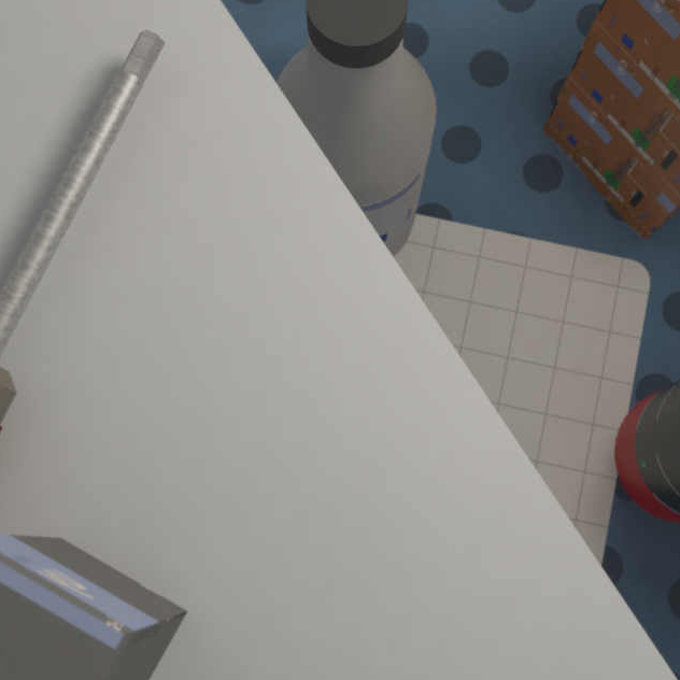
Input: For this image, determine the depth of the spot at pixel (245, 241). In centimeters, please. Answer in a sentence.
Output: I'd estimate 25.8 centimeters.
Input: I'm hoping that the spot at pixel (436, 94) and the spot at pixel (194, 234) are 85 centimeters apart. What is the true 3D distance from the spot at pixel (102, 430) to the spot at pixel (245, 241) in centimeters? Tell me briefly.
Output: About 4.8 centimeters apart.
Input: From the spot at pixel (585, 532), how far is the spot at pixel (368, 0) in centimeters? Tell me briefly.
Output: Around 29.2 centimeters.
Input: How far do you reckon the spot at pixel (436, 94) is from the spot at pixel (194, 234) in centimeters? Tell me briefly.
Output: Approximately 36.1 centimeters.
